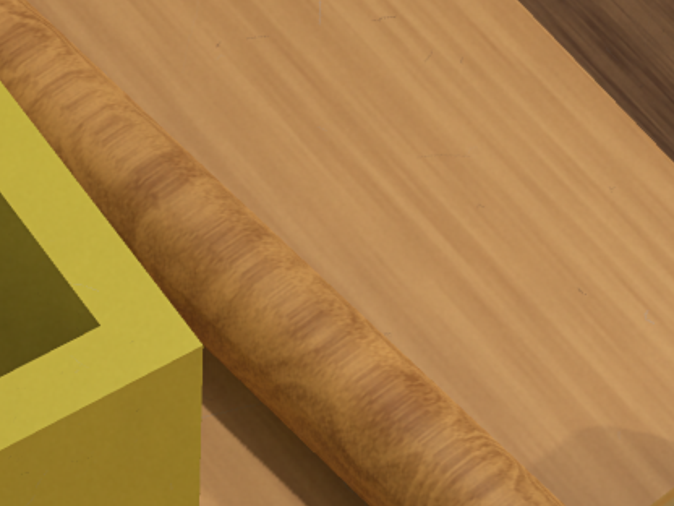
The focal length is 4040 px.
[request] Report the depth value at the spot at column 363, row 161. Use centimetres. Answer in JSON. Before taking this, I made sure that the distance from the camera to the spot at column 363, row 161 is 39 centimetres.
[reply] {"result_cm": 39}
